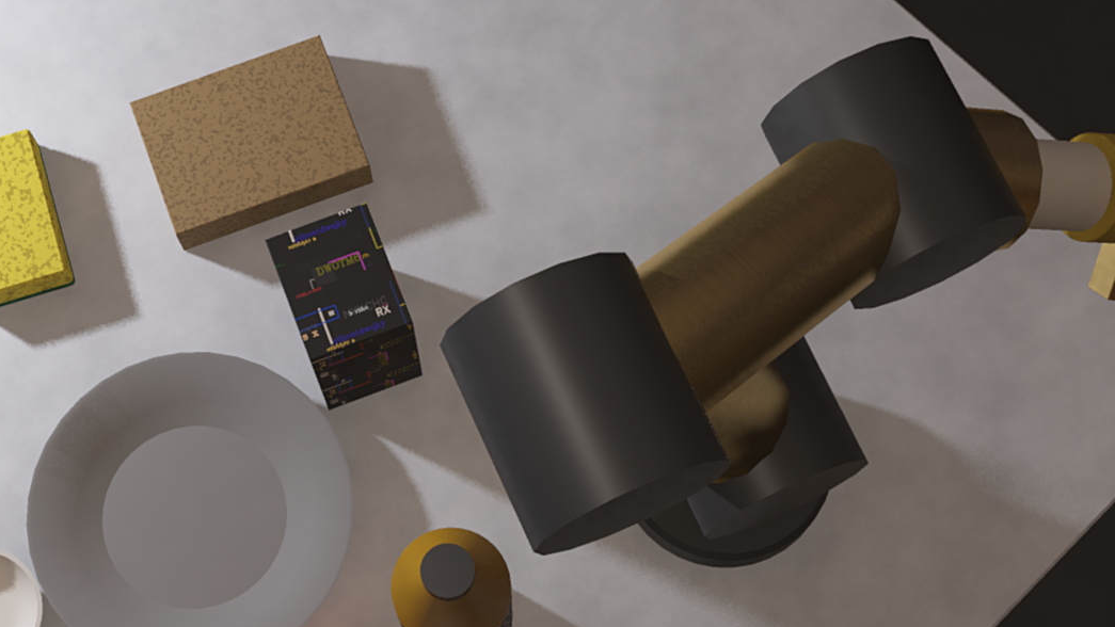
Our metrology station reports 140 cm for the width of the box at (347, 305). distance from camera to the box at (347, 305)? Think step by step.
140 cm can't be right, so I'll go by the picture.
True span ≈ 6.4 cm
Endpoints: (297, 324), (398, 287)
Span in pixels = √((398 - 297)² + (324 - 287)²) = 108 px
Focal length ≈ 2100 px
Depth = focal length · true span / span in pixels = 2100 · 6.4 / 108 = 124.4 cm
